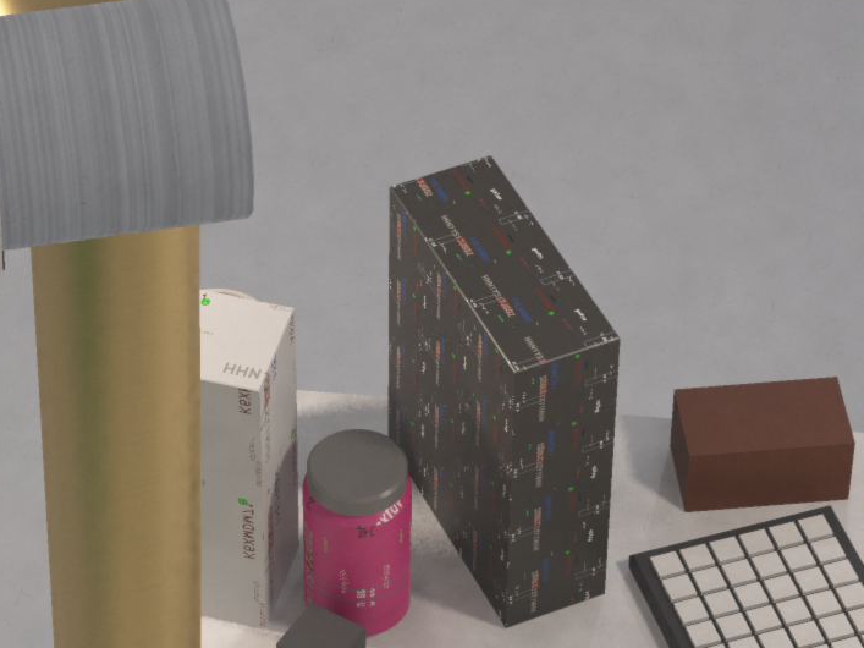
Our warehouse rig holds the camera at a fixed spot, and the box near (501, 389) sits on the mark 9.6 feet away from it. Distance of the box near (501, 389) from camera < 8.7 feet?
no

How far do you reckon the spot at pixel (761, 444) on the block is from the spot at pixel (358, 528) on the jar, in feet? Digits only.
1.2

